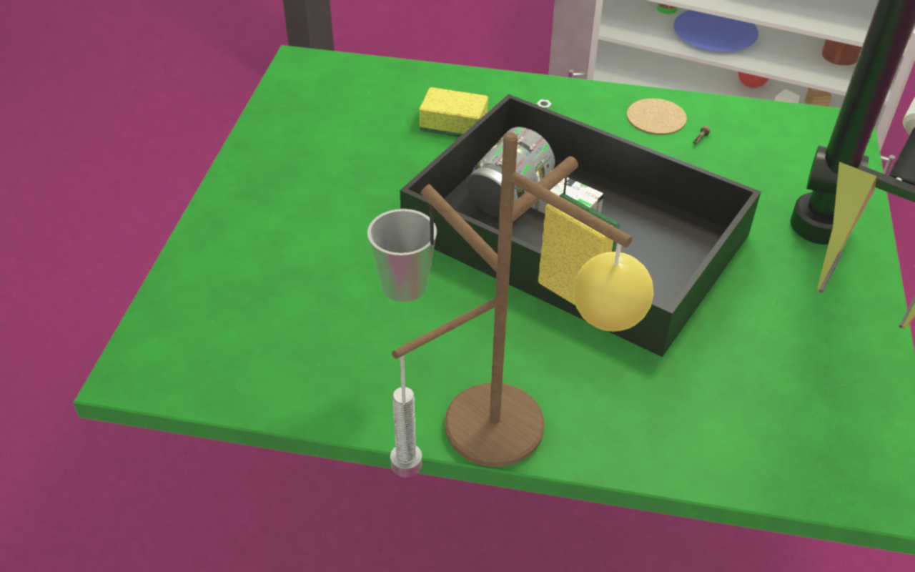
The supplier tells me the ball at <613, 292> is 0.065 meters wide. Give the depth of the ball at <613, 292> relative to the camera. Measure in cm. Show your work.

Real span = 6.5 cm (given)
Opposite edges: (573, 291), (653, 291)
Span in pixels = 653 - 573 = 80 px
Focal length ≈ 1010 px
Depth = focal length * real span / span in pixels = 1010 * 6.5 / 80 = 82.1 cm
